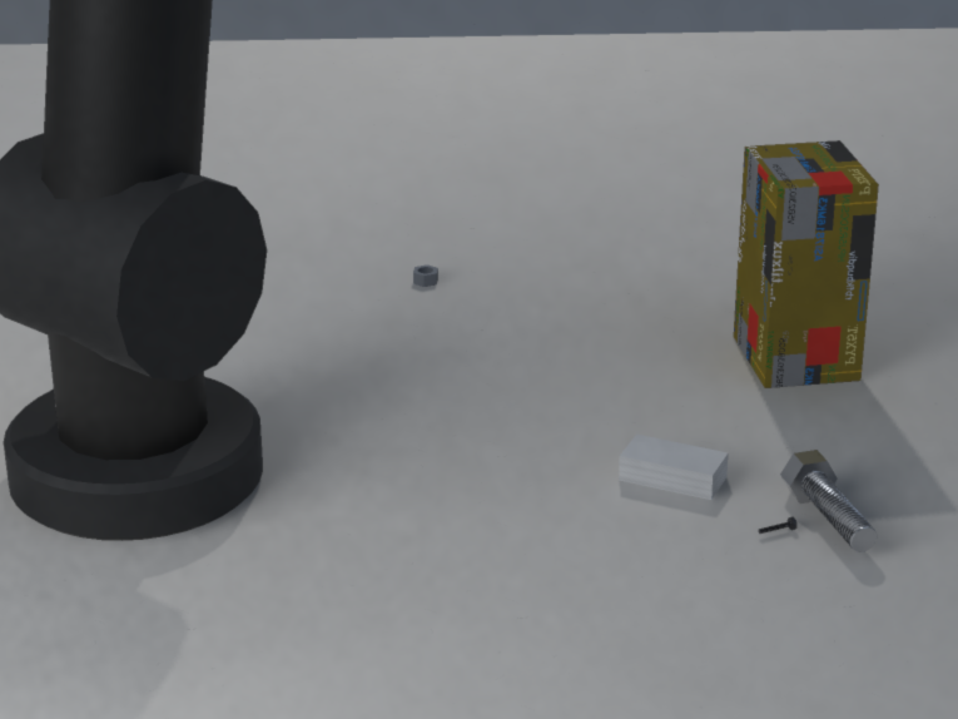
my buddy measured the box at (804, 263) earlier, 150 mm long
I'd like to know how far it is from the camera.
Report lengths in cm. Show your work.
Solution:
Actual size = 15.0 cm (given)
Edges: (798, 384), (813, 142)
Size in the image = √((813 - 798)² + (384 - 142)²) = 242 px
Focal length ≈ 2110 px
Distance from the camera = focal length · actual size / size in the image = 2110 · 15.0 / 242 = 130.8 cm
